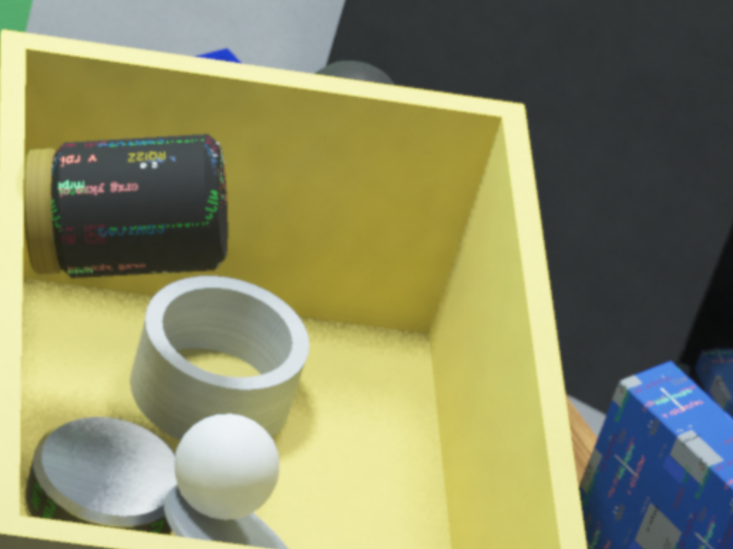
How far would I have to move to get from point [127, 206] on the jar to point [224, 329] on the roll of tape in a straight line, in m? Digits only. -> 0.21
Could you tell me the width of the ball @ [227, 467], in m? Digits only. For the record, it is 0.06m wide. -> 0.06
